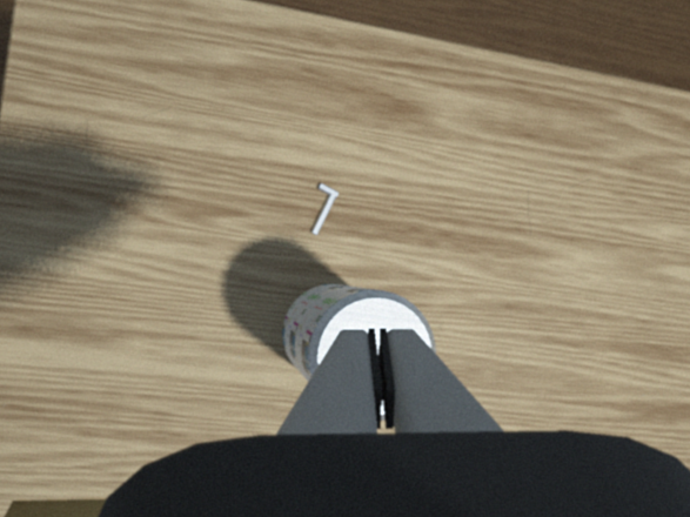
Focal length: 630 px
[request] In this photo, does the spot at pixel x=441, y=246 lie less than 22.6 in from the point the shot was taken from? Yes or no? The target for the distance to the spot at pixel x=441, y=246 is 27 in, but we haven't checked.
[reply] Yes
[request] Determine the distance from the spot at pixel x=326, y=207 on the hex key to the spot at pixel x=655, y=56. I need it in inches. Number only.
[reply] 52.6
